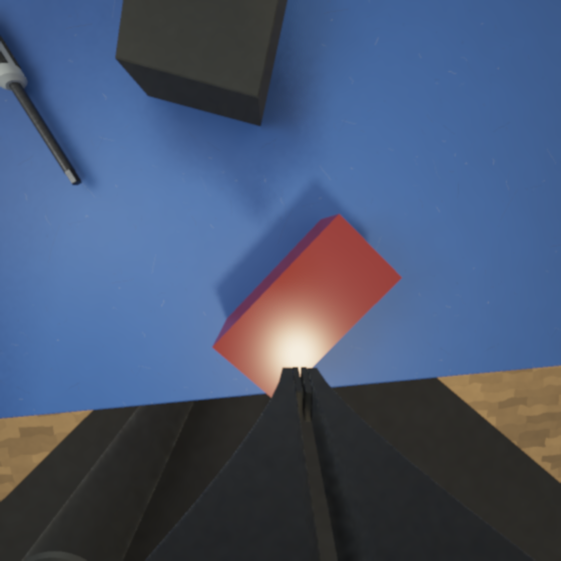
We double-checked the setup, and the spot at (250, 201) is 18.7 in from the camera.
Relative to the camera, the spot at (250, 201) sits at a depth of 18.7 in.
